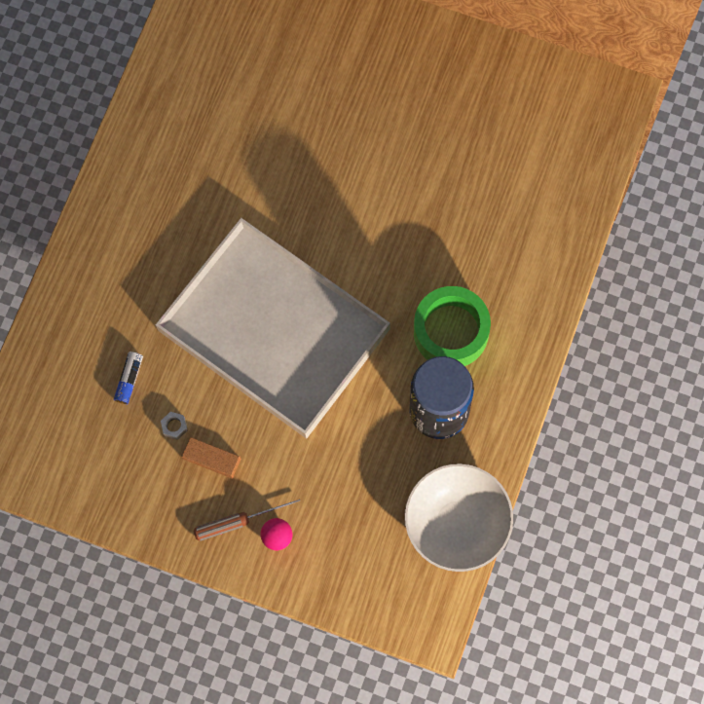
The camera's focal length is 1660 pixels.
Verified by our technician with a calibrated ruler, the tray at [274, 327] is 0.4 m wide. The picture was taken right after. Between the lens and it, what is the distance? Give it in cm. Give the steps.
True size ≈ 40.0 cm (your figure)
Endpoints: (198, 272), (349, 381)
Size in pixels = sqrt((349 - 198)^2 + (381 - 272)^2) = 186 px
Distance from the camera = focal length * true size / size in pixels = 1660 * 40.0 / 186 = 357.0 cm
